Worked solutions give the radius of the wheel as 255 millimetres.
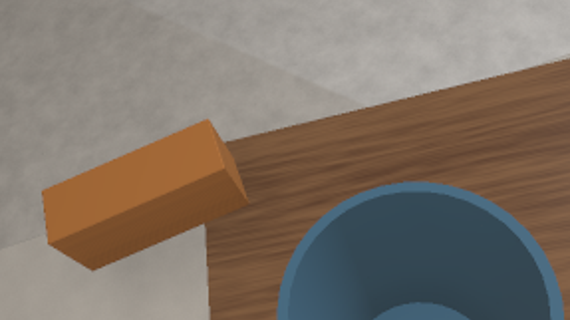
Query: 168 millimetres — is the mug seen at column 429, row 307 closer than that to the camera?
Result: no
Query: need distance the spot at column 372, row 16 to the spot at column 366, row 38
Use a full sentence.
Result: As the crow flies, the spot at column 372, row 16 to the spot at column 366, row 38 is 67 millimetres.
